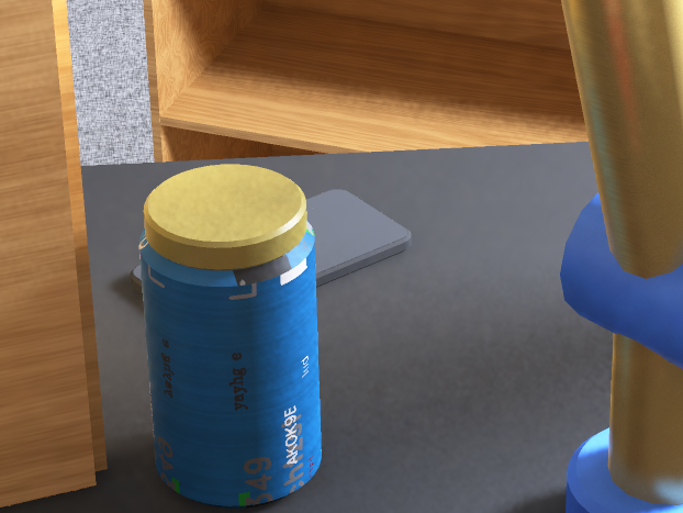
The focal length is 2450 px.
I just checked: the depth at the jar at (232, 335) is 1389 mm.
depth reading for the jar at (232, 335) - 1389 mm.
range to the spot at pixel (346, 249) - 1693 mm.
